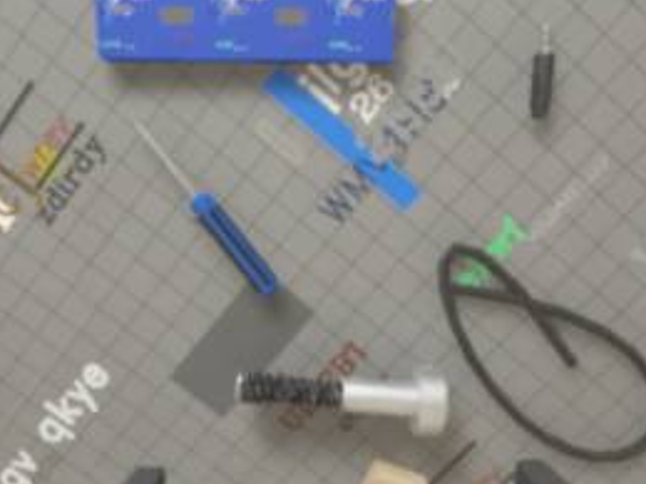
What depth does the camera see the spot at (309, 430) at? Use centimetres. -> It's about 34.4 cm away.
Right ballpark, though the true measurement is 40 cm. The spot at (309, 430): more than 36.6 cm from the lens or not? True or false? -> True
